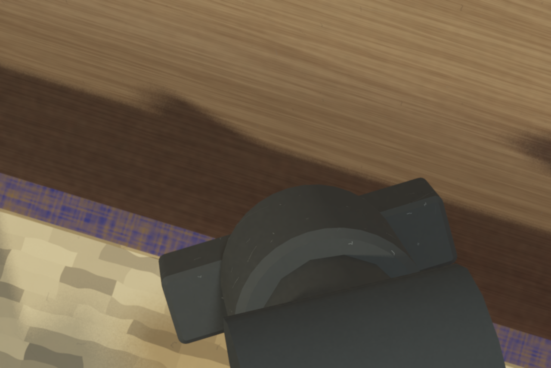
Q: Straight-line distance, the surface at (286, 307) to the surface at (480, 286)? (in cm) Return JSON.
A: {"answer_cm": 97.5}
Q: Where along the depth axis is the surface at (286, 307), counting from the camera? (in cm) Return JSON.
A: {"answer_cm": 51.1}
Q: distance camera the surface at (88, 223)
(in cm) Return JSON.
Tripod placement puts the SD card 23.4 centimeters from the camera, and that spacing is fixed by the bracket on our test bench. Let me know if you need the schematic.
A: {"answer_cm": 165}
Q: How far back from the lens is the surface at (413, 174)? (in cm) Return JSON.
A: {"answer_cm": 111.2}
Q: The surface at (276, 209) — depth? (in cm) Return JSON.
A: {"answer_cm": 62.1}
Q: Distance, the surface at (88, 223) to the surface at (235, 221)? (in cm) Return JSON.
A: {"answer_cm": 19.9}
